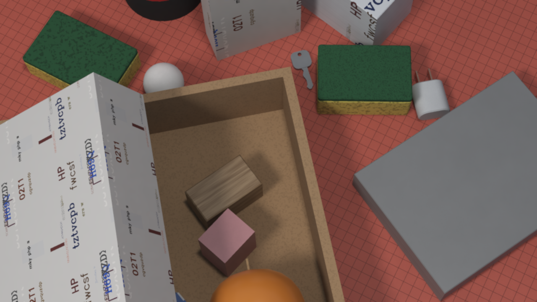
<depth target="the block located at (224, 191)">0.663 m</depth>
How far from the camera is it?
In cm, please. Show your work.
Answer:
Distance = 66.3 cm (given)
No estimate is needed, so the answer is 66.3 cm.
